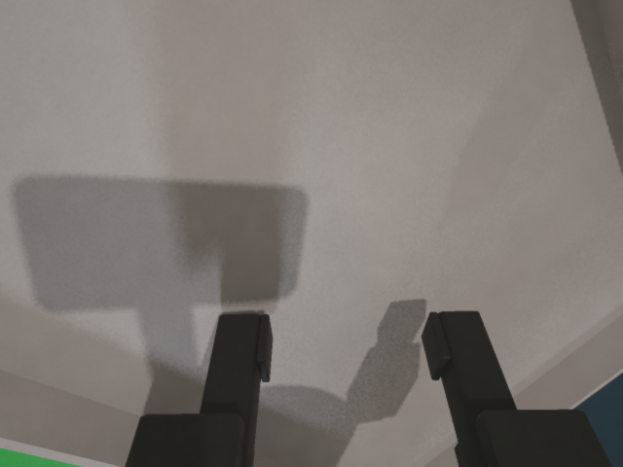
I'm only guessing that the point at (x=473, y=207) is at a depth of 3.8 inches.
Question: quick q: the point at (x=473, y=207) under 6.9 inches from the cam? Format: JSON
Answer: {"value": true}

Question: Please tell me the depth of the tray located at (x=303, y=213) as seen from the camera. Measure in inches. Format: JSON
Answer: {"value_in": 4.1}

